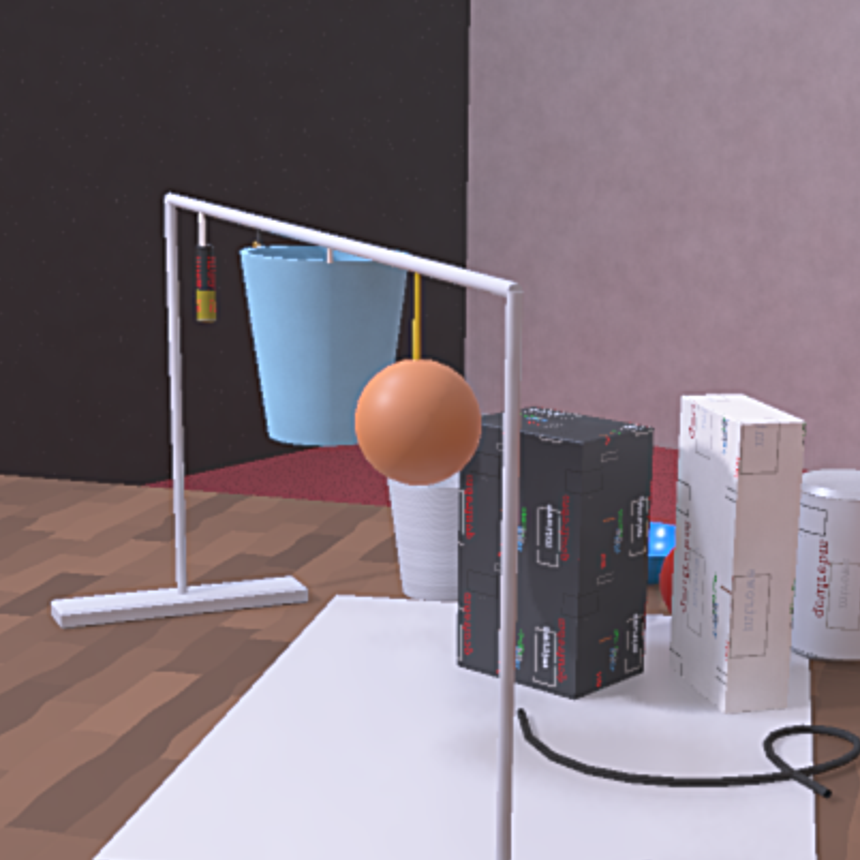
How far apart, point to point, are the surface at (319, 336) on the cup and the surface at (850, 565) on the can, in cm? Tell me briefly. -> 37.2 cm
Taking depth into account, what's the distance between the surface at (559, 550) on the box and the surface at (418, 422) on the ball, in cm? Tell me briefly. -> Around 26.4 cm, point to point.
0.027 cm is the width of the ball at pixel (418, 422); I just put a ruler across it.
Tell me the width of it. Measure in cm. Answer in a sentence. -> About 5.2 cm, going by the photo. Is 0.027 cm a typo?
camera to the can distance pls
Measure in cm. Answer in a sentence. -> Its depth is about 105.1 cm.
